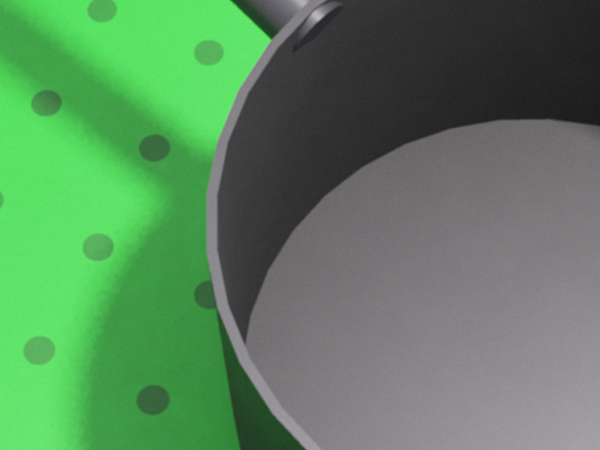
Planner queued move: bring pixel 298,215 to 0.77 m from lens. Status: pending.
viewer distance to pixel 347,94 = 0.78 m
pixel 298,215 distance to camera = 0.81 m
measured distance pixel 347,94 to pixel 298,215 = 0.05 m
